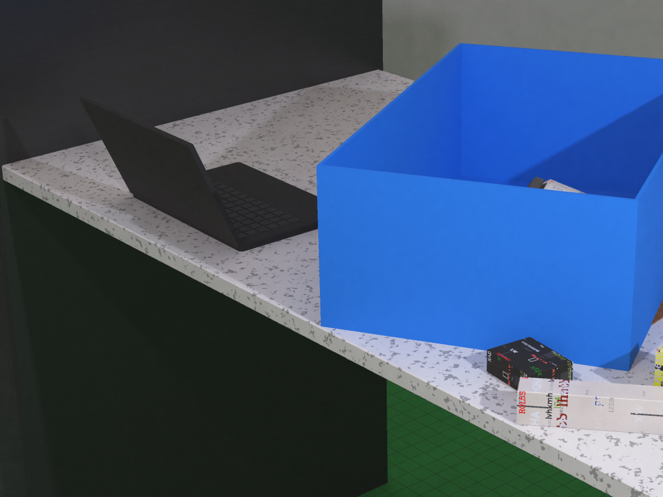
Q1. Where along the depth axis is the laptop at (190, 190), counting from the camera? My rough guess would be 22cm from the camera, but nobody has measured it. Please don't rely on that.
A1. 231cm

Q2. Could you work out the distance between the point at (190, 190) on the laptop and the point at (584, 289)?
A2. 65cm

